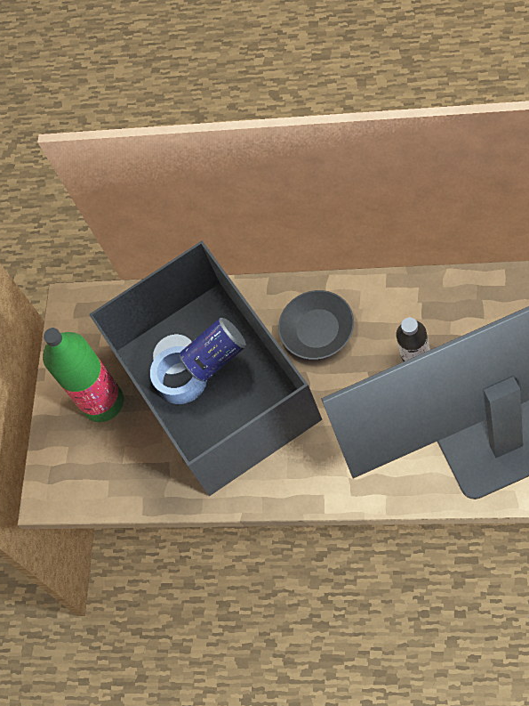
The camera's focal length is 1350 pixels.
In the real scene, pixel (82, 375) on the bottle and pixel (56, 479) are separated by 0.27 m, point to point.
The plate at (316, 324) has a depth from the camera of 2.66 m.
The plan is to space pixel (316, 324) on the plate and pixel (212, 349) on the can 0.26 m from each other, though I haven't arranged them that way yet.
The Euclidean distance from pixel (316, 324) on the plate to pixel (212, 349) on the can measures 0.24 m.
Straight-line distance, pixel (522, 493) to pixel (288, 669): 0.89 m.
